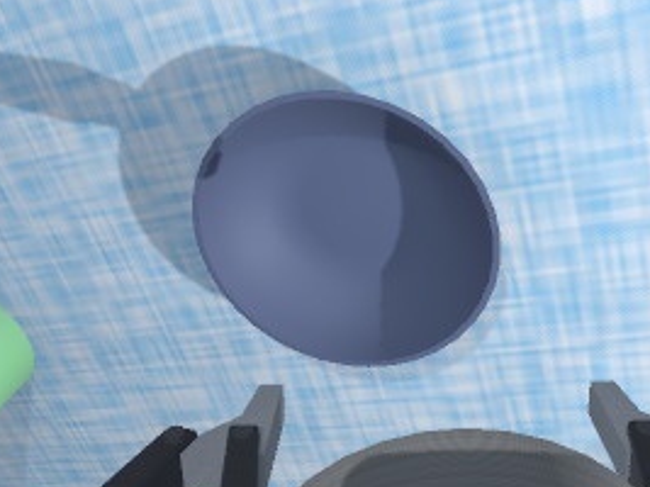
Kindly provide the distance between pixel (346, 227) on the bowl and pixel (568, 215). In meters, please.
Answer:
Straight line: 0.099 m.
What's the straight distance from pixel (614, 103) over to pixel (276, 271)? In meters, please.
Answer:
Roughly 0.167 m in a straight line.
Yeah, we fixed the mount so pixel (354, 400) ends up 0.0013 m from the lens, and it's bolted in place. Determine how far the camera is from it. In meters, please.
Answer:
Roughly 0.368 m. The 0.0013 m figure must have the wrong number or unit.
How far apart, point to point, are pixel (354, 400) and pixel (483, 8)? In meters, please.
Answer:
It's about 0.219 m.
